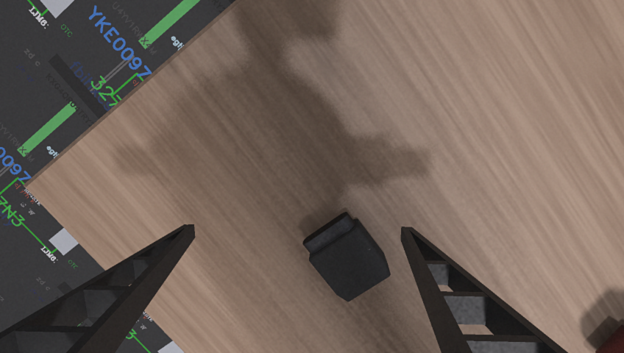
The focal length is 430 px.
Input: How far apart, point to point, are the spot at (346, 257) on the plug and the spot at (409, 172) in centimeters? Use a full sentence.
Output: The distance from the spot at (346, 257) on the plug to the spot at (409, 172) is 4.7 cm.
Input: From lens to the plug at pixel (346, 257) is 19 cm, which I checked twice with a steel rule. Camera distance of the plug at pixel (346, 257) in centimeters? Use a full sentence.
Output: The plug at pixel (346, 257) is at a depth of 19 cm.
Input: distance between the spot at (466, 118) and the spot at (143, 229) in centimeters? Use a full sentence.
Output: The Euclidean distance from the spot at (466, 118) to the spot at (143, 229) measures 15.6 cm.
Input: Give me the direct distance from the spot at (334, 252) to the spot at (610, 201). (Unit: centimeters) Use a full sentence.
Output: Taking depth into account, the spot at (334, 252) and the spot at (610, 201) are 12.5 cm apart.
